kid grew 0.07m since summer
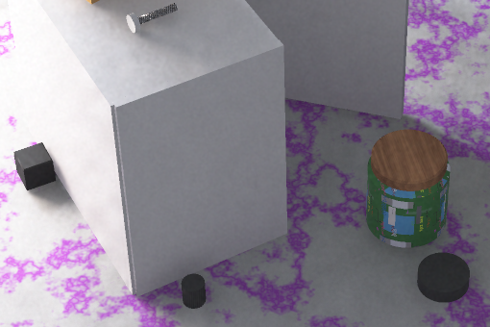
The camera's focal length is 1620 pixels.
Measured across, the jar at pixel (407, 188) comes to 0.08m.
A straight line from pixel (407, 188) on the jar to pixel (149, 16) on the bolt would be 0.32m long.
